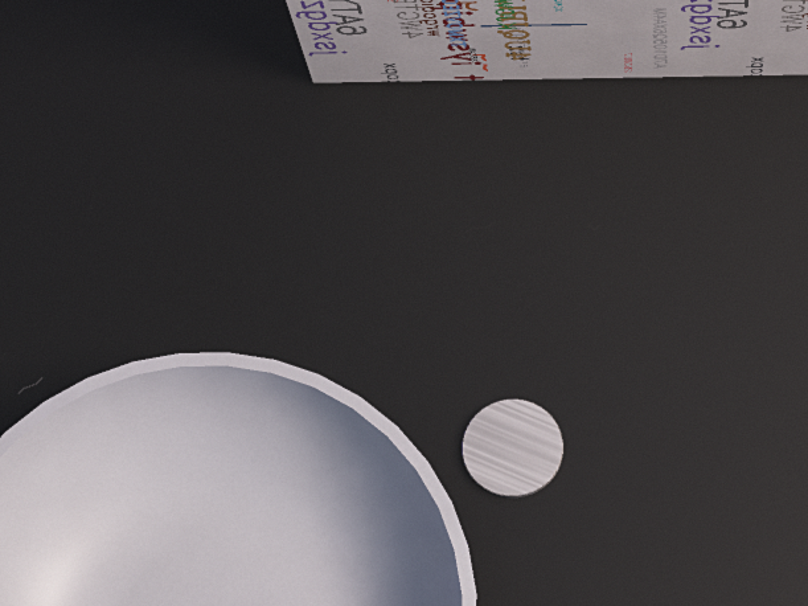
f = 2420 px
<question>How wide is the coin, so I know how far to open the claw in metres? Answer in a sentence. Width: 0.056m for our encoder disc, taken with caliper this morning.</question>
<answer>That'd be about 0.022m.</answer>
